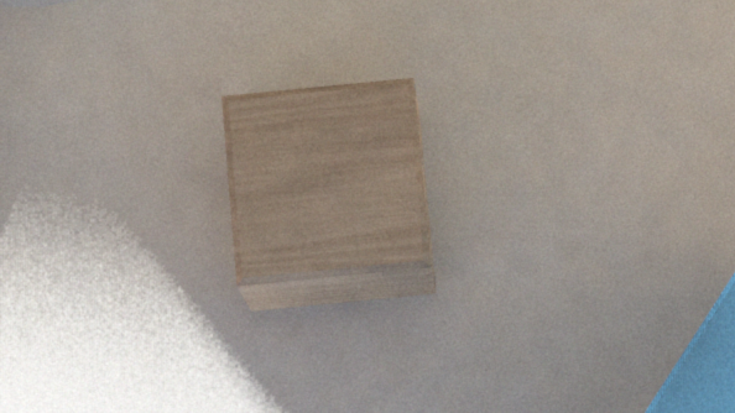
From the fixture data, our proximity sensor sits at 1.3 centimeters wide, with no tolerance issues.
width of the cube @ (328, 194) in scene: 4 centimeters.
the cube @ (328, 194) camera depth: 68.4 centimeters.
